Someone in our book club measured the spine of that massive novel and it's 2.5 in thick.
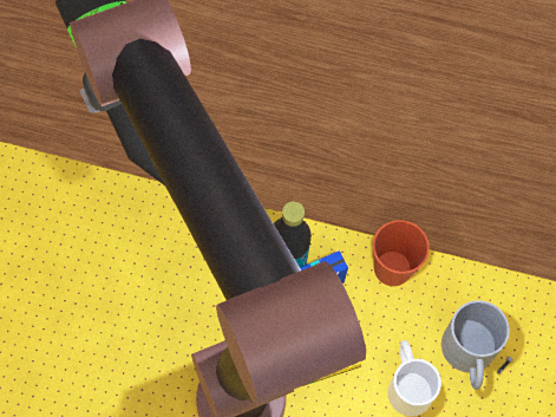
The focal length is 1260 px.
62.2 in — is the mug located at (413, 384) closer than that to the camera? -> No
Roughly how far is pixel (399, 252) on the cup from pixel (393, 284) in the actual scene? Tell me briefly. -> Around 2.3 in.
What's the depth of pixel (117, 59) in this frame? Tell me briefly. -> 54.1 in.
